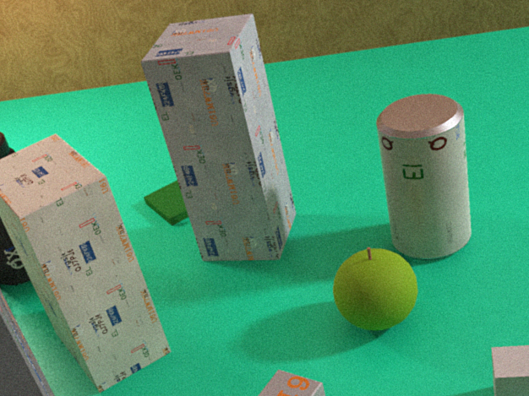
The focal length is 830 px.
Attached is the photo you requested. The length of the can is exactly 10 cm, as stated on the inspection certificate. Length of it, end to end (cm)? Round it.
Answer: It's 10 cm long.
